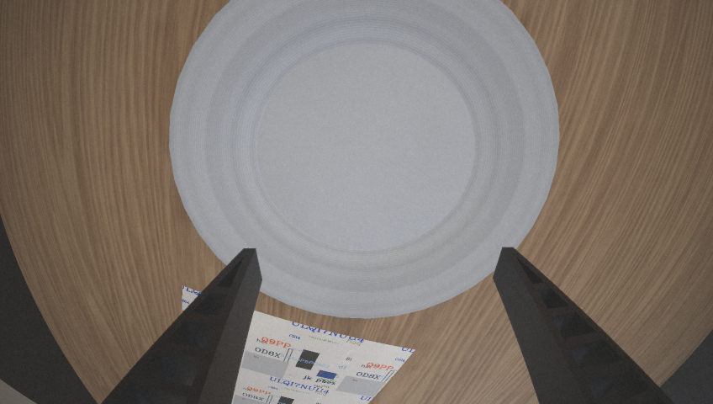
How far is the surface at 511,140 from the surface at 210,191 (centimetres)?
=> 17.9 centimetres.
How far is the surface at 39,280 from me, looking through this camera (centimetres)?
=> 25.4 centimetres.
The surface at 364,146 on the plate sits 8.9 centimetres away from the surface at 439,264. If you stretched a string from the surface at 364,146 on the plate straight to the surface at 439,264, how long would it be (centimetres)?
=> 8.9 centimetres.
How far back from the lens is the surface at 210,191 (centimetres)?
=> 17.7 centimetres.
